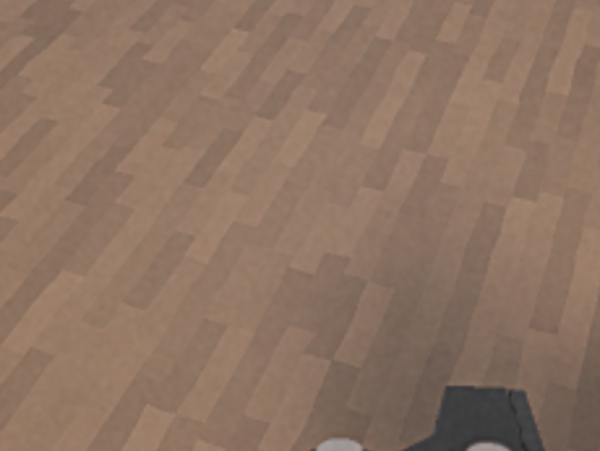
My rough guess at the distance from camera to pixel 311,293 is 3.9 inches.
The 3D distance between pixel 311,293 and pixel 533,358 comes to 3.4 inches.
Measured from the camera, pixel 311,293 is 11.5 inches away.
